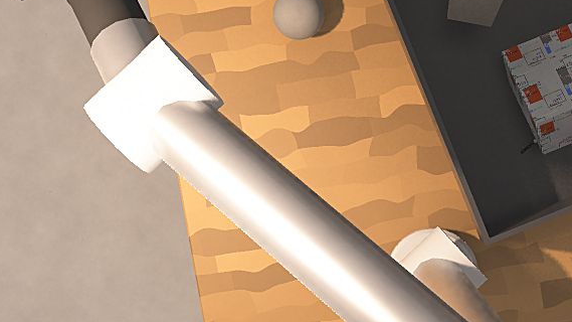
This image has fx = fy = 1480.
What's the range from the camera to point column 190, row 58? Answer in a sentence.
The distance between the lens and point column 190, row 58 is 1662 millimeters.
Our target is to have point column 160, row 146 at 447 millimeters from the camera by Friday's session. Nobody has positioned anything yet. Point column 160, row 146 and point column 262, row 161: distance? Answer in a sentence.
Point column 160, row 146 and point column 262, row 161 are 89 millimeters apart.
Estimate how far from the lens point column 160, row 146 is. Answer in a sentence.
Relative to the camera, point column 160, row 146 sits at a depth of 1174 millimeters.
